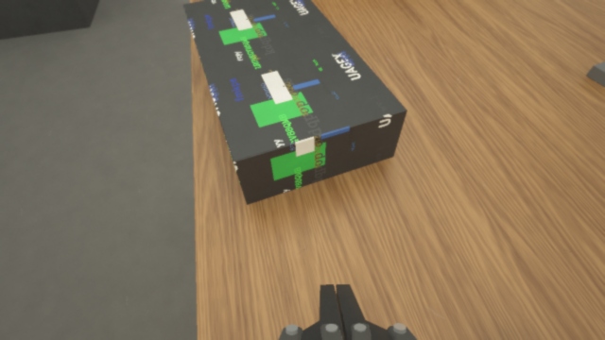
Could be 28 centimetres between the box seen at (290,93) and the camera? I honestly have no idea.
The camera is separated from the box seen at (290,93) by 23.5 centimetres.
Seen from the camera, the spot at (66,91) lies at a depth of 145.4 centimetres.
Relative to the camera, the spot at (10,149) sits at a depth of 124 centimetres.
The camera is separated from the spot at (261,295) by 19.8 centimetres.
